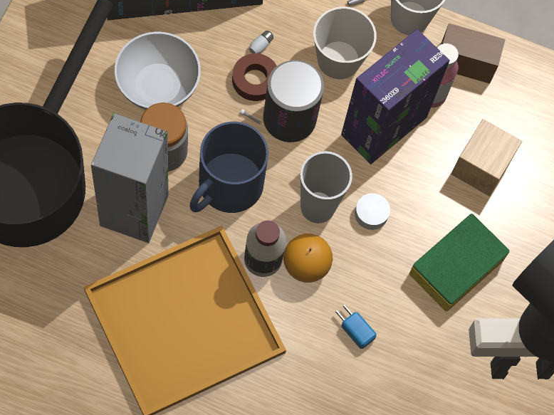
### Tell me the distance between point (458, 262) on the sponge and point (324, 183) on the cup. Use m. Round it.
0.2

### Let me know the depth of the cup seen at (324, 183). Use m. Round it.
1.9

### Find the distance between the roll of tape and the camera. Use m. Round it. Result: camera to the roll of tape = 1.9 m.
1.9

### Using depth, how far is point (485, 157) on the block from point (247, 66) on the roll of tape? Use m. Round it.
0.3

